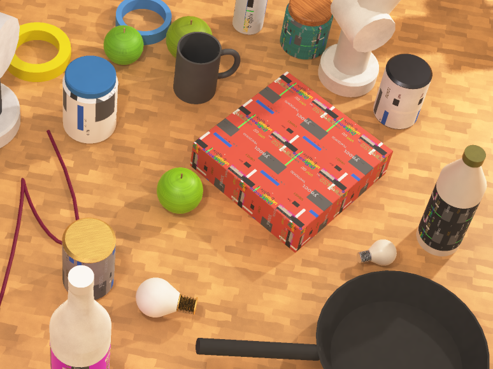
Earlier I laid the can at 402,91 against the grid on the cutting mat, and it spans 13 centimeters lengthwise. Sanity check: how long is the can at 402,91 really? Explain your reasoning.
True size ≈ 13.0 cm (as stated)
Answer: 13.0 cm
